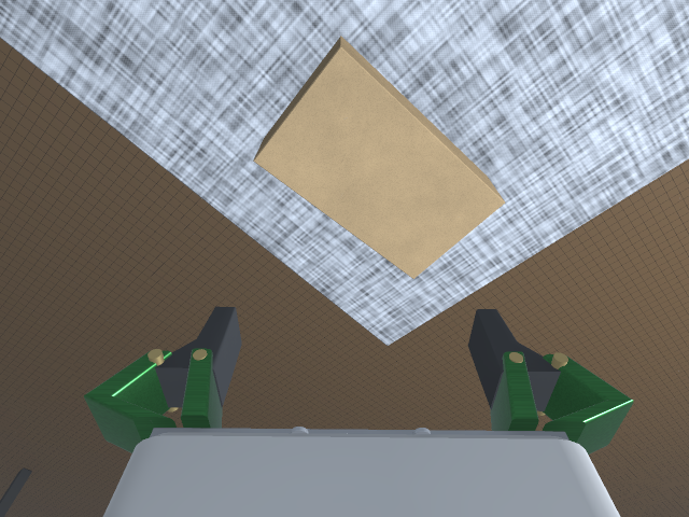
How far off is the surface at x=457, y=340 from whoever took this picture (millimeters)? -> 1700
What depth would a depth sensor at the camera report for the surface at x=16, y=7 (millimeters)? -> 358
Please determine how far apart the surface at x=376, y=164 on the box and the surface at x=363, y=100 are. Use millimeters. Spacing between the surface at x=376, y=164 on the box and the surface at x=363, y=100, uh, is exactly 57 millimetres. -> 57
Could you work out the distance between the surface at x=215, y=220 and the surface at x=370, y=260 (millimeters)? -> 993
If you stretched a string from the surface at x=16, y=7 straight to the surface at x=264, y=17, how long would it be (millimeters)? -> 215
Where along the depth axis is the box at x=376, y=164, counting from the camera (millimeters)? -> 375
